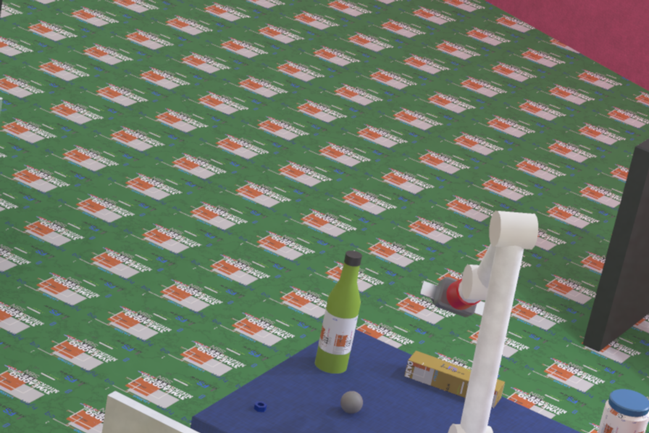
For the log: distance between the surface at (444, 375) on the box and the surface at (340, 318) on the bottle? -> The Euclidean distance from the surface at (444, 375) on the box to the surface at (340, 318) on the bottle measures 0.7 ft.
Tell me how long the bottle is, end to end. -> Along its longest axis, the bottle measures 0.8 ft.
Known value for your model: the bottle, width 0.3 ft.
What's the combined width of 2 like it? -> That would be 0.6 ft.
